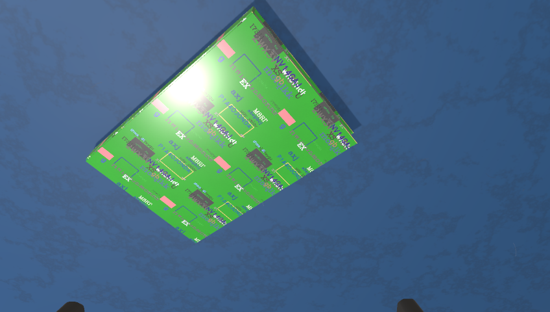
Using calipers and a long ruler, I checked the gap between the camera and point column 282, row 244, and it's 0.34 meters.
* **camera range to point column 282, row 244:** 0.34 meters
